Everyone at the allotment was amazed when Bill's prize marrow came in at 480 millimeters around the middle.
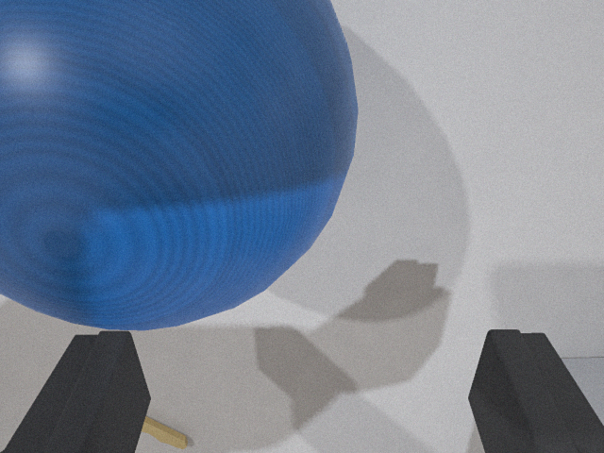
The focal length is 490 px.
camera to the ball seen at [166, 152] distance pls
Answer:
48 millimeters.
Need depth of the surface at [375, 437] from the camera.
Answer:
189 millimeters.
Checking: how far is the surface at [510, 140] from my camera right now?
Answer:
116 millimeters.
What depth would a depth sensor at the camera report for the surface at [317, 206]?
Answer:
65 millimeters.
